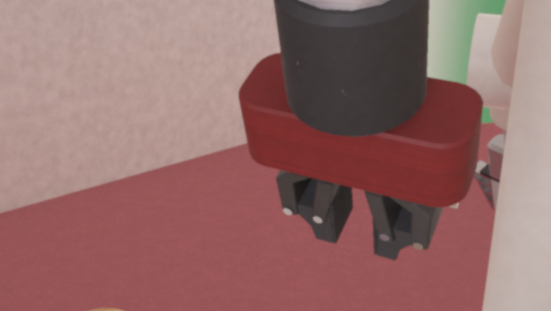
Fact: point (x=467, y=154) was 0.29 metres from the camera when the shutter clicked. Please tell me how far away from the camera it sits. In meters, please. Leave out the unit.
0.29

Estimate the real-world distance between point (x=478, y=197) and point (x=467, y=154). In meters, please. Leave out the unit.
4.09

